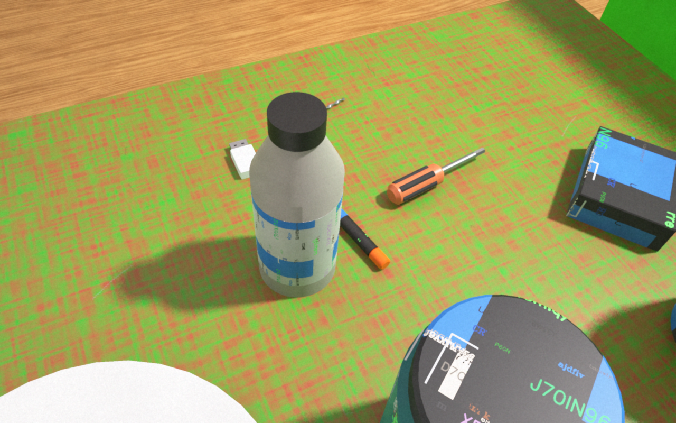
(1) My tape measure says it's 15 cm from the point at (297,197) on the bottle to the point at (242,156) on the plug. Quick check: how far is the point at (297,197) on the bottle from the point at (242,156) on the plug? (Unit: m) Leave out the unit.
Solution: 0.15
